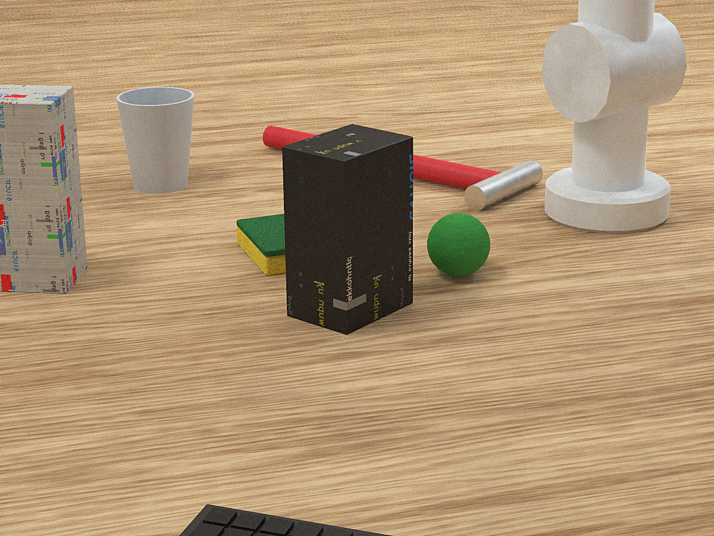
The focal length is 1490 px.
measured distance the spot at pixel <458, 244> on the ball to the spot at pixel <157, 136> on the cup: 39.9 cm
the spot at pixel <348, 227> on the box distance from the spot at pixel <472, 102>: 77.7 cm
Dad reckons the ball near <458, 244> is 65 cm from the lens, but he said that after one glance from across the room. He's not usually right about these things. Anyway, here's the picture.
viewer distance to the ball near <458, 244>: 130.9 cm
